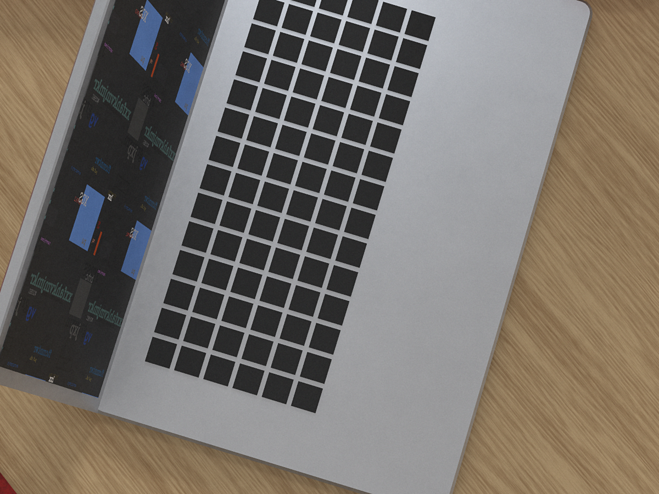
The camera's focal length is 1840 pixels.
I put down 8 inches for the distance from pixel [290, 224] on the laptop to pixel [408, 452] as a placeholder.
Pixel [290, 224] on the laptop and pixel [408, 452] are 6.3 inches apart.
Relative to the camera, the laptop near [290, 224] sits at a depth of 45.5 inches.
